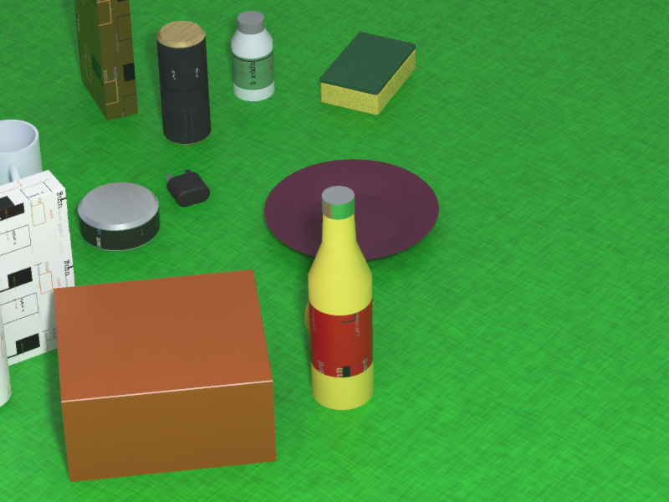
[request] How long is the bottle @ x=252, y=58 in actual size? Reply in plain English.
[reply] My estimate is 10 cm.
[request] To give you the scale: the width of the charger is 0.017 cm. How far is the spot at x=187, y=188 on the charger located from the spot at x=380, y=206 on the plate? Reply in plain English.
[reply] Straight line: 21 cm.
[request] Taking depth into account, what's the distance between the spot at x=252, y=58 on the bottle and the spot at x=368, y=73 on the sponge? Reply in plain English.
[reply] They're about 13 cm apart.
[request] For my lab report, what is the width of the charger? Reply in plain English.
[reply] Roughly 4 cm. The 0.017 cm figure must have the wrong number or unit.
